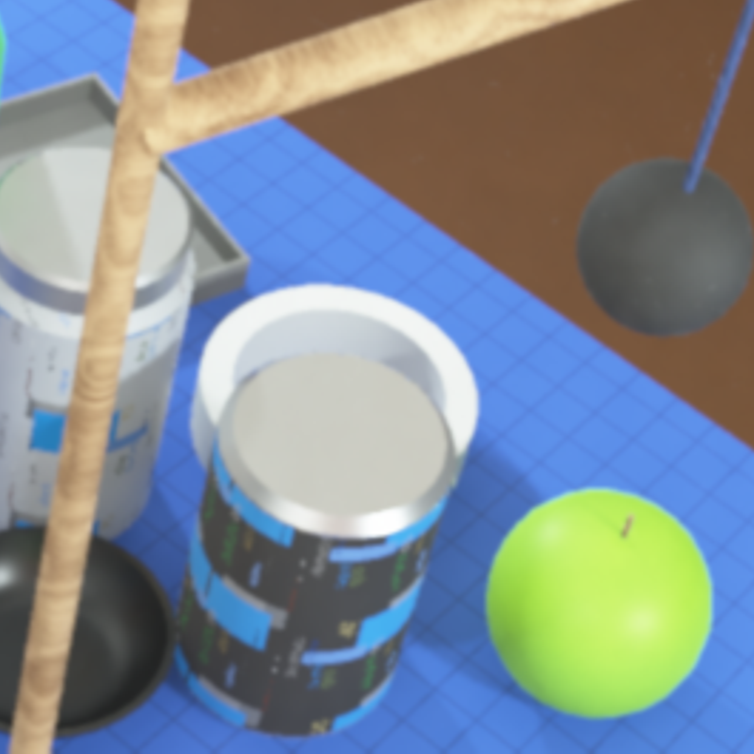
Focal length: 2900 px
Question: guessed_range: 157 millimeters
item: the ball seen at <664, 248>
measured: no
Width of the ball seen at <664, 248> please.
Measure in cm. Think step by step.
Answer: Distance ≈ 71.5 cm
Edge pixels: (579, 247), (752, 247)
Apparent span = 752 − 579 = 173 px
Actual span = distance × apparent span / focal length = 71.5 × 173 / 2900 = 4.3 cm
